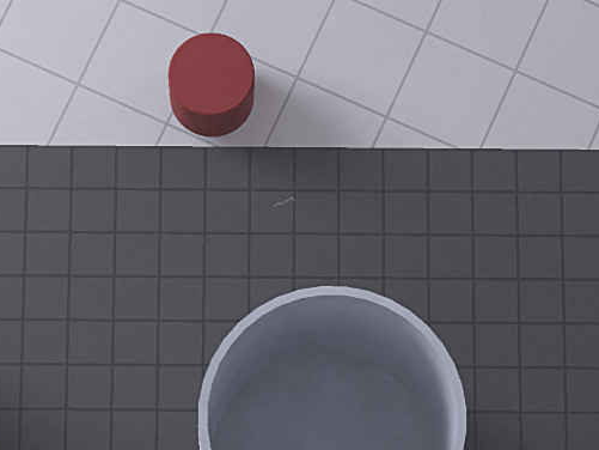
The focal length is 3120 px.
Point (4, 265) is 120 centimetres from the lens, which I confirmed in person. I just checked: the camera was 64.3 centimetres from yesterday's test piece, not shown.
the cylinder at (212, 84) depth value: 118.6 centimetres
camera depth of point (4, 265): 120 centimetres
